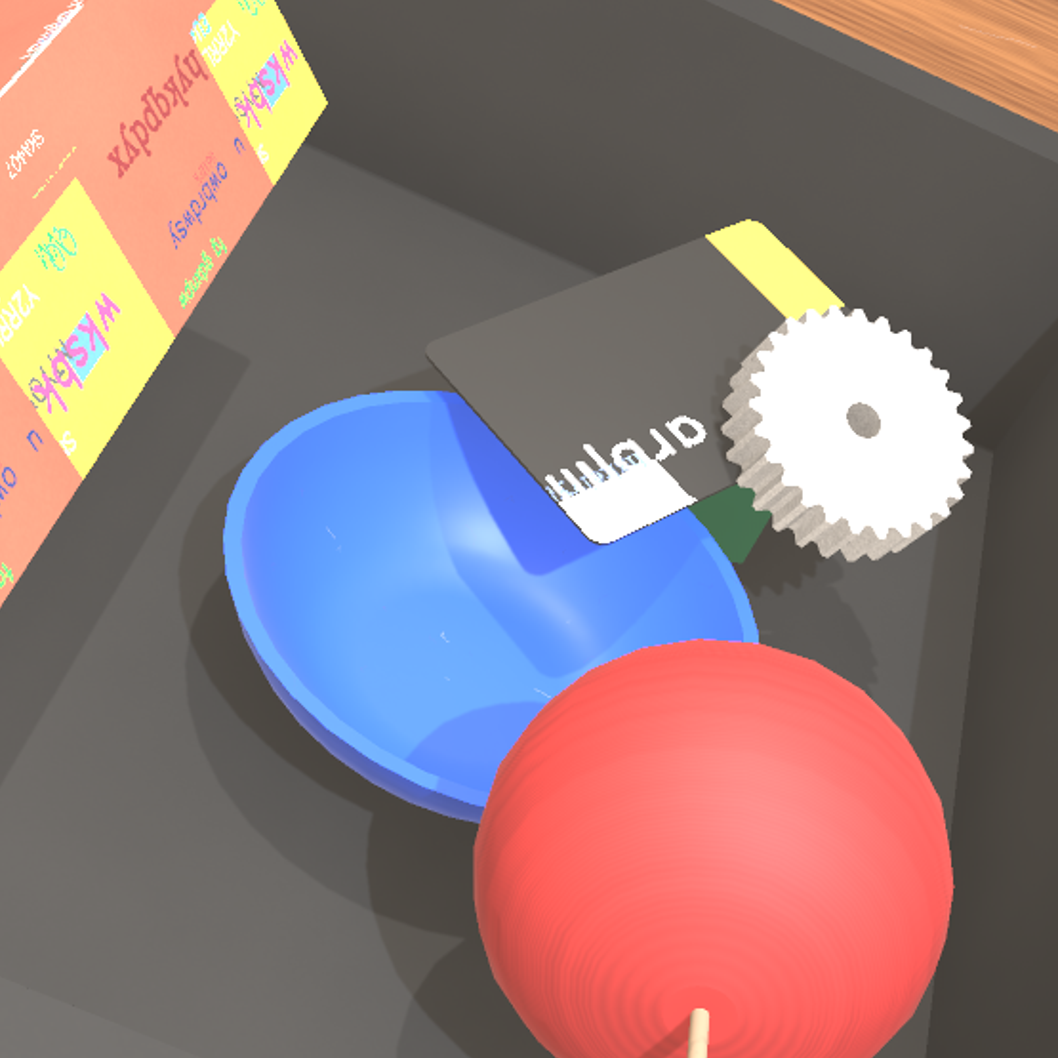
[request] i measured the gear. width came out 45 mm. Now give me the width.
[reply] 45 mm
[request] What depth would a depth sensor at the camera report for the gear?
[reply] 362 mm
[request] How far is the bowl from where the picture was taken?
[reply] 371 mm
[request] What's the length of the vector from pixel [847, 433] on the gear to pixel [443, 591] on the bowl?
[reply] 79 mm
